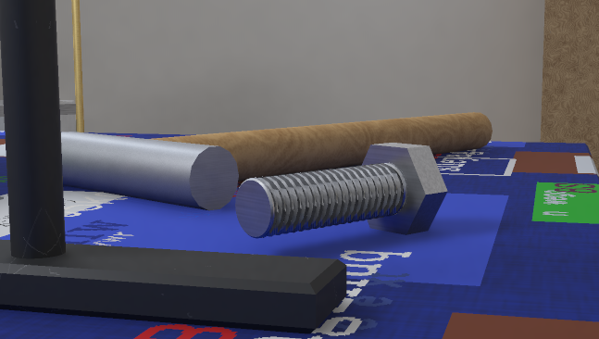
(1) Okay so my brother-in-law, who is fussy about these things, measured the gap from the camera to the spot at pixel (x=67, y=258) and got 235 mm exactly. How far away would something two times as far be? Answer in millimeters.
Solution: Going by the figure you gave, it's 470 mm.
